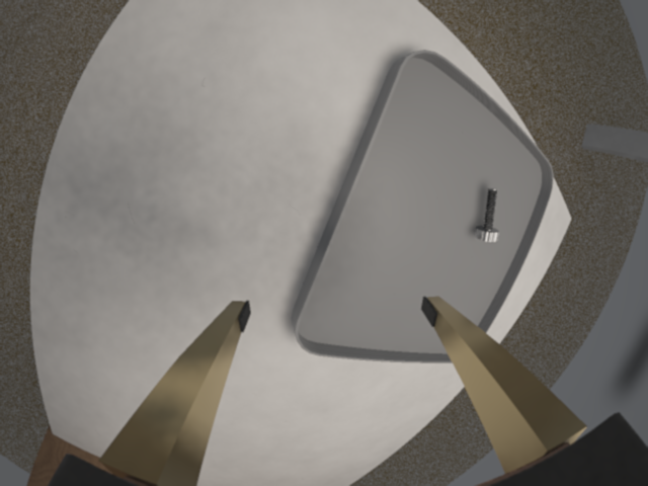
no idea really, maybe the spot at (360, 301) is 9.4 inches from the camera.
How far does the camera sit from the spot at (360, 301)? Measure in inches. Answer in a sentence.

The depth is 8.9 inches.

